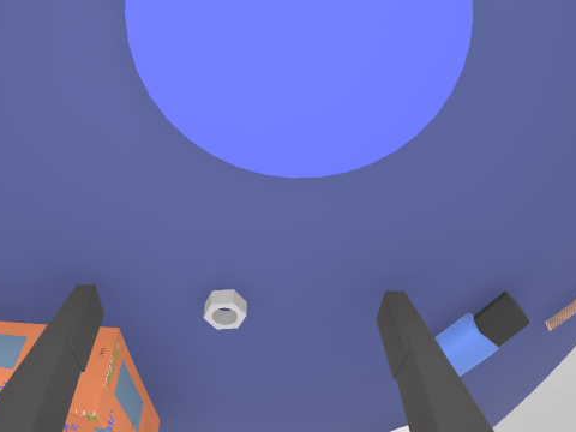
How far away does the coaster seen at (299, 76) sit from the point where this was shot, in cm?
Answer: 9.1 cm
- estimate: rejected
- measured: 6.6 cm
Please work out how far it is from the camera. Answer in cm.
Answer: 6.6 cm
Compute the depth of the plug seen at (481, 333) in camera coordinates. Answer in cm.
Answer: 10.5 cm
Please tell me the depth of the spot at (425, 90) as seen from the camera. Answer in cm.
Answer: 6.9 cm
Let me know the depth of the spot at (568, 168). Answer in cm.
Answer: 8.6 cm
